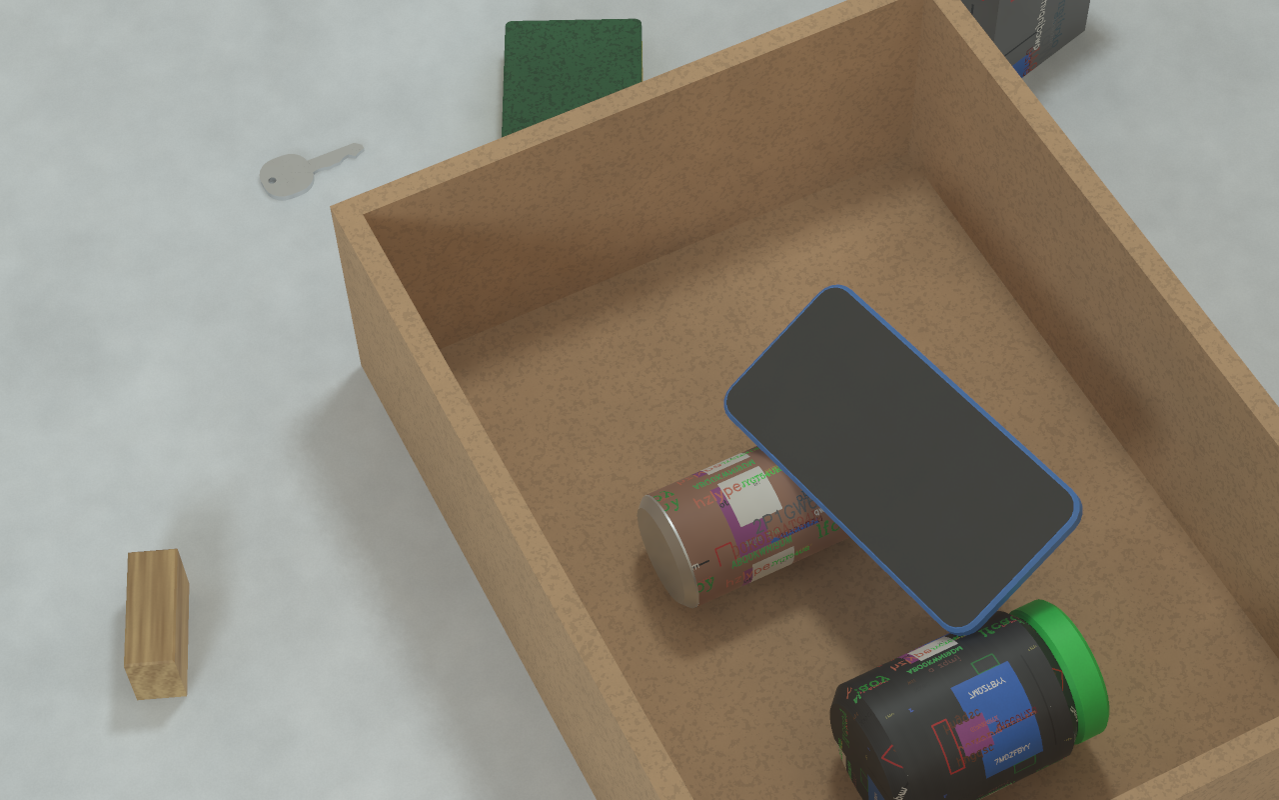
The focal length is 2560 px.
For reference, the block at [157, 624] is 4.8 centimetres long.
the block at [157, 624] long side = 4.8 centimetres
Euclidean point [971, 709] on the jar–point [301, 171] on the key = 34.2 centimetres
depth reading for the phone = 81 centimetres
